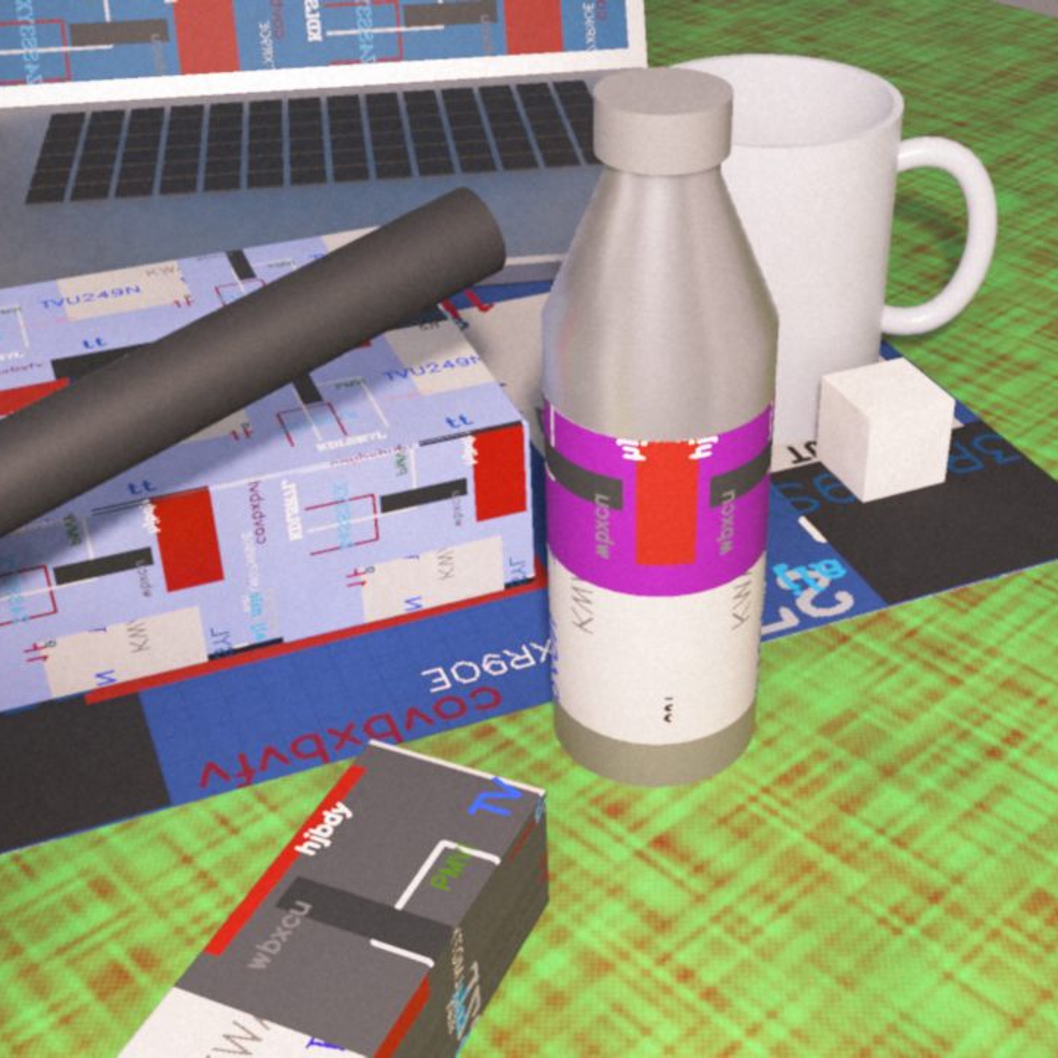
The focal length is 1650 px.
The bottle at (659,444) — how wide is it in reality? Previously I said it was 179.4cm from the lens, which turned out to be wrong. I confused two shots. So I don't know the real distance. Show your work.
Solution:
Depth ≈ 38.3 cm
Opposite edges: (544, 427), (772, 427)
Size in the image = 772 − 544 = 228 px
Real size = depth × size in the image / focal length = 38.3 × 228 / 1650 = 5.3 cm
